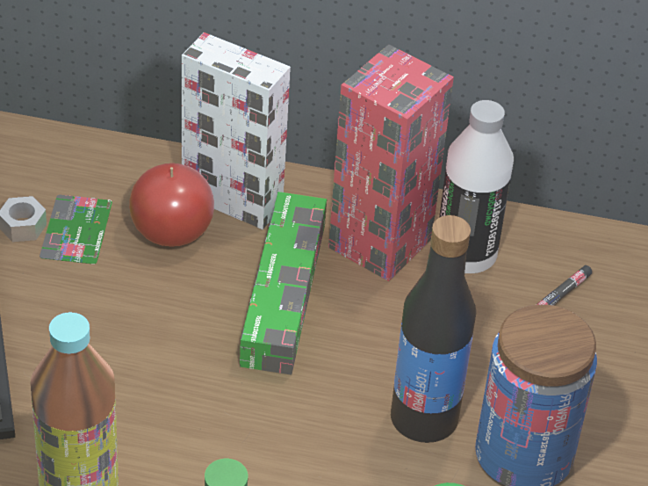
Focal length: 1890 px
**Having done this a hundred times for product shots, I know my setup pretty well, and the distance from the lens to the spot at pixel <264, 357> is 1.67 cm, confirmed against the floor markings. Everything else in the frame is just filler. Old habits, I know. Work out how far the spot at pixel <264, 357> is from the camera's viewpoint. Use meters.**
I think there's been a mix-up: it looks like 1.67 metres, not 1.67 cm.

